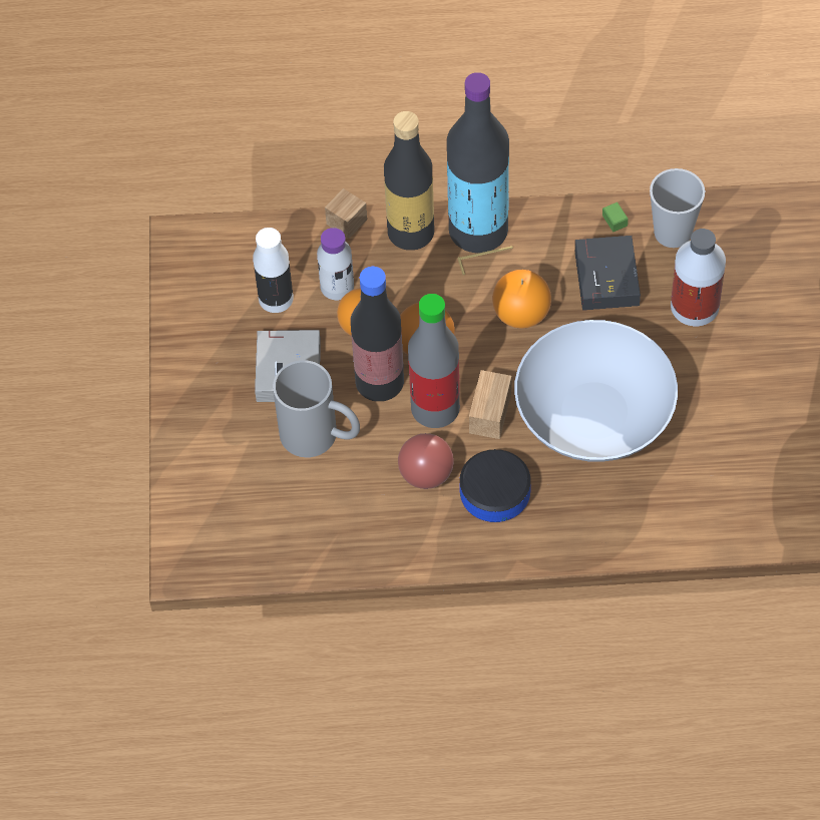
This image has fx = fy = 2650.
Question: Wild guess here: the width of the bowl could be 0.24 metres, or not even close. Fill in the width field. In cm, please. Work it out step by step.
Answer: Distance from the camera: about 322.0 cm
Opposite edges: (542, 337), (649, 444)
Apparent span = sqrt((649 - 542)^2 + (444 - 337)^2) = 151 px
True span = distance from the camera * apparent span / focal length = 322.0 * 151 / 2650 = 18.3 cm
